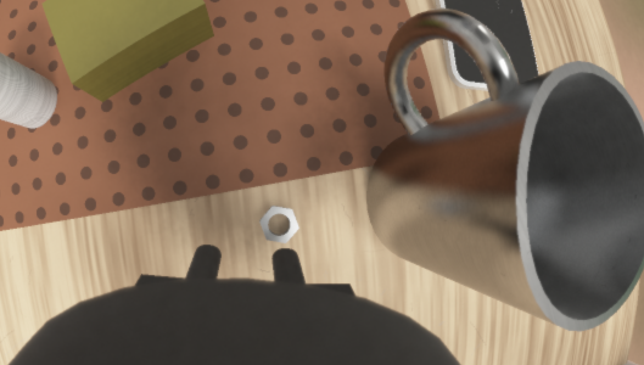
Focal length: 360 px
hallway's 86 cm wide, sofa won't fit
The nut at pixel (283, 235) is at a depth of 16.3 cm.
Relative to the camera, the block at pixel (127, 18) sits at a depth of 12.8 cm.
